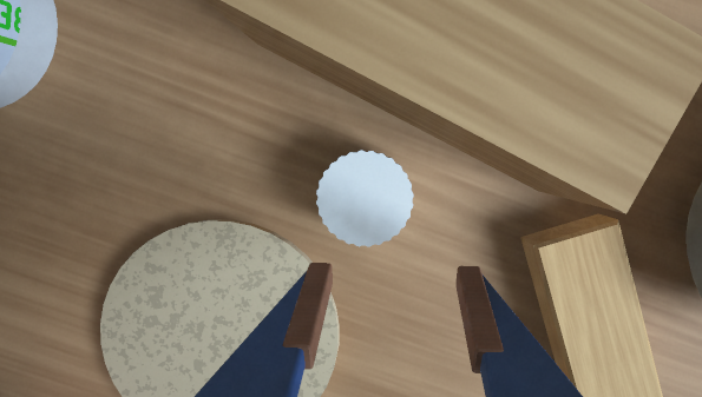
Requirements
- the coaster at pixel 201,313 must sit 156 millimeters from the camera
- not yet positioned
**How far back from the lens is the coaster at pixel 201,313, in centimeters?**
16.4 centimeters

